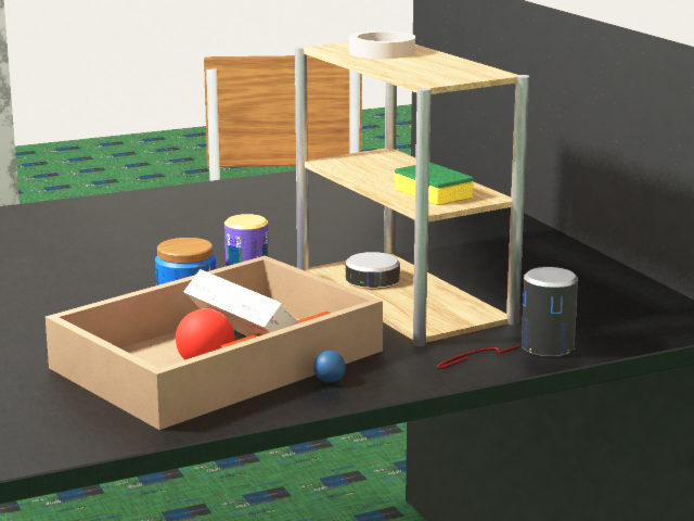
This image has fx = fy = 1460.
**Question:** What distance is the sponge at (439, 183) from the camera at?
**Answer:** 6.7 feet

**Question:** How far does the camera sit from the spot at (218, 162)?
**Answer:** 12.9 feet

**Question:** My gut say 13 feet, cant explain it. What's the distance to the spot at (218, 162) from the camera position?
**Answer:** 12.9 feet

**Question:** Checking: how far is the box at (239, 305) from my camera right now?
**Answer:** 6.5 feet

